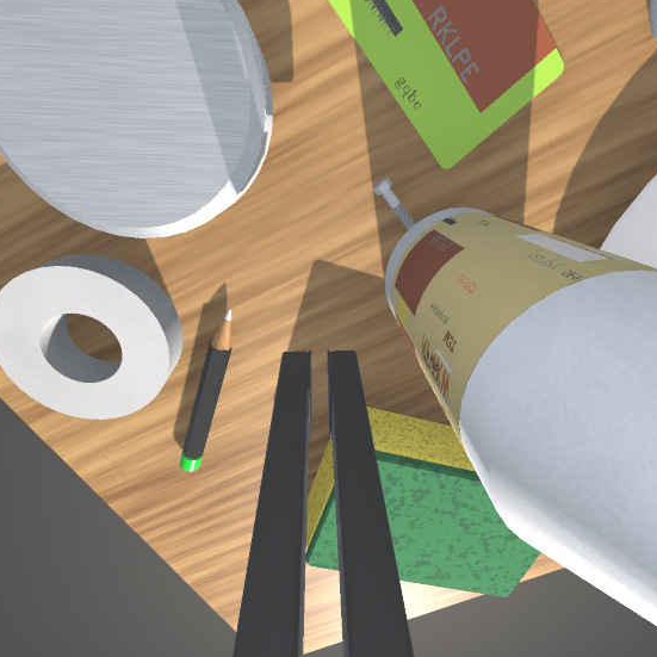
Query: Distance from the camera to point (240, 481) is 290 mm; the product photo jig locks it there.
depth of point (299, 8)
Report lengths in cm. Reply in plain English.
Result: Measured from the camera, point (299, 8) is 17.7 cm away.
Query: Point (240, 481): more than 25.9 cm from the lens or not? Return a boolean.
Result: true
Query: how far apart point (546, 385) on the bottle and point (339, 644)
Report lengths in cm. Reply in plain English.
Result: A string stretched from point (546, 385) on the bottle to point (339, 644) would measure 289.8 cm.
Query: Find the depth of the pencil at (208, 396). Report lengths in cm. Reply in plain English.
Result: Relative to the camera, the pencil at (208, 396) sits at a depth of 24.4 cm.
